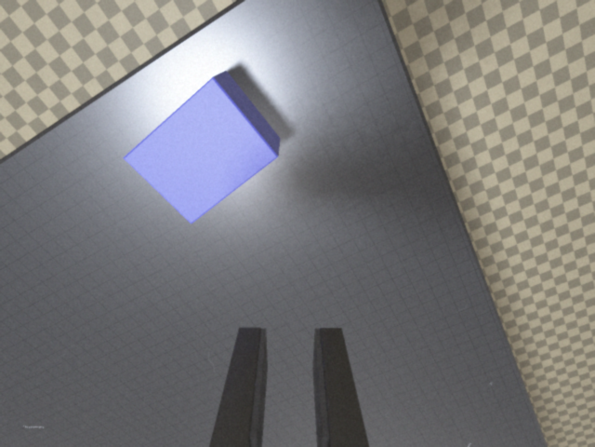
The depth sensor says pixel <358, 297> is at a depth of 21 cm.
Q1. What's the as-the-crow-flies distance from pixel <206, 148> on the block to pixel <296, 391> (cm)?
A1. 18.5

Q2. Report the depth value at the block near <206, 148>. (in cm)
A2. 13.7

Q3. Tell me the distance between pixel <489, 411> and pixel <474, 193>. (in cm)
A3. 73.5

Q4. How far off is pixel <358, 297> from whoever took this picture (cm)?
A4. 21

